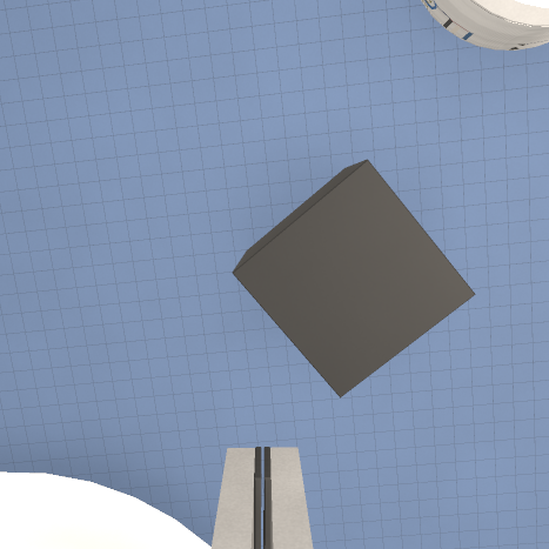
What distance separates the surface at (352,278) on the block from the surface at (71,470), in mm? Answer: 171
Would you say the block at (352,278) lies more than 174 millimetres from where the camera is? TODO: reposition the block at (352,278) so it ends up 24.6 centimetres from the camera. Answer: No.
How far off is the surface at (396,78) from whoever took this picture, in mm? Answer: 181
